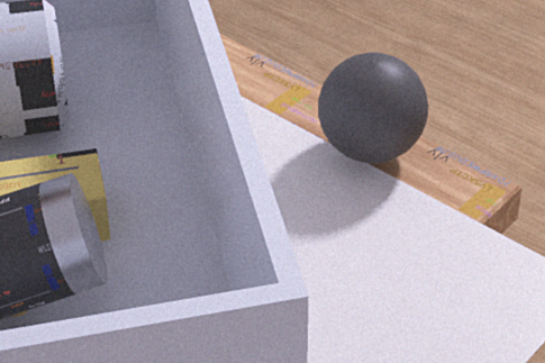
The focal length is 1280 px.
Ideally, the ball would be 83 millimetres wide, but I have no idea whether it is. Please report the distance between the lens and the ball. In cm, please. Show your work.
Physical size: about 6.4 cm
Edge pixels: (318, 107), (427, 107)
Size in pixels = 427 - 318 = 109 px
Distance = focal length * physical size / size in pixels = 1280 * 6.4 / 109 = 75.2 cm
